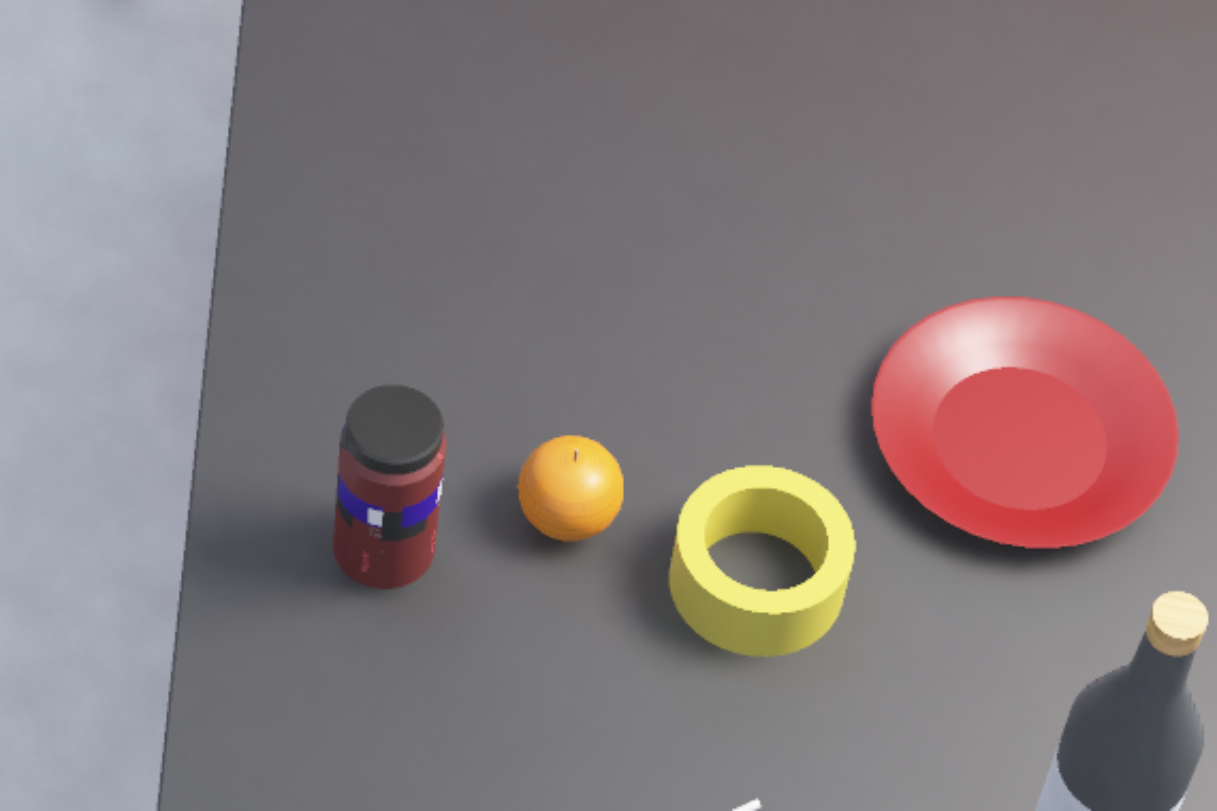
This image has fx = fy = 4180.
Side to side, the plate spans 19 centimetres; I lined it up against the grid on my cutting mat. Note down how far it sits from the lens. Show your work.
True size = 19.0 cm (from the question)
Endpoints: (878, 373), (1171, 471)
Size in pixels = √((1171 − 878)² + (471 − 373)²) = 309 px
Distance = focal length × true size / size in pixels = 4180 × 19.0 / 309 = 257.0 cm
